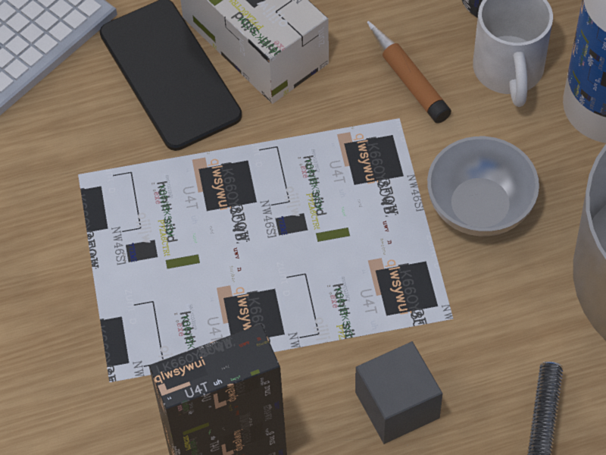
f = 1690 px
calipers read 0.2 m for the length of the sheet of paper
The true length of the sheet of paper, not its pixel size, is 0.2 m.
